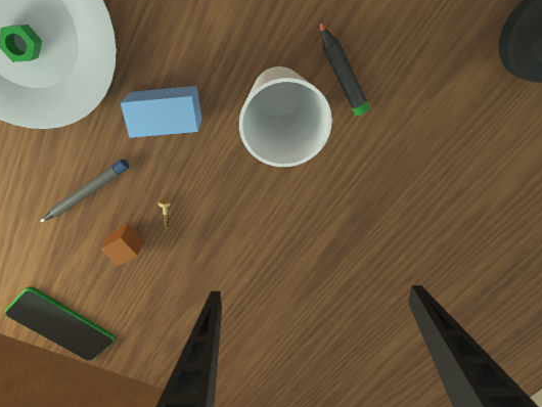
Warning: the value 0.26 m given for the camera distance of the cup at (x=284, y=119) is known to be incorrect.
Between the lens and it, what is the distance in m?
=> Roughly 0.433 m
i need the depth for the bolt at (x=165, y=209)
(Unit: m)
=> Roughly 0.489 m
